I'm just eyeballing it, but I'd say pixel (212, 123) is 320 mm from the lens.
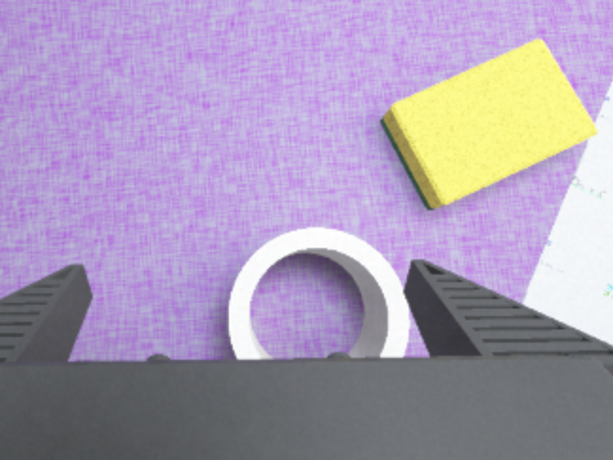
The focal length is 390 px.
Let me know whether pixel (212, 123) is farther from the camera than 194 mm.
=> Yes.
